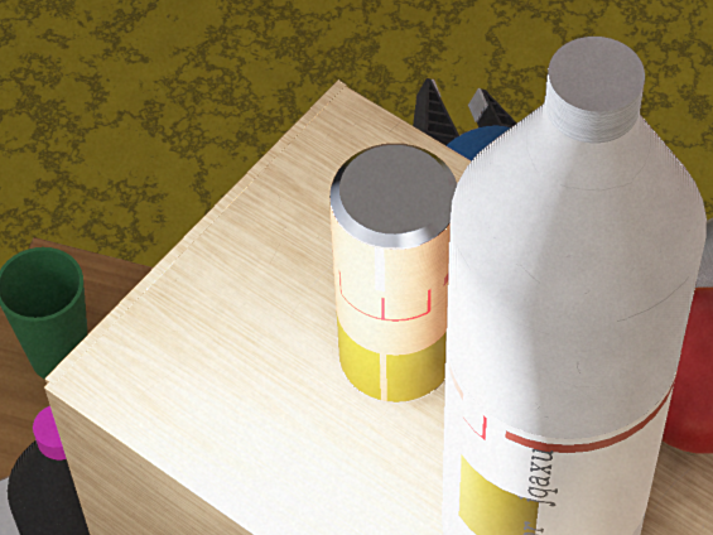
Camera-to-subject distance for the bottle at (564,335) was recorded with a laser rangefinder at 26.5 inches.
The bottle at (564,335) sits 26.5 inches from the camera.
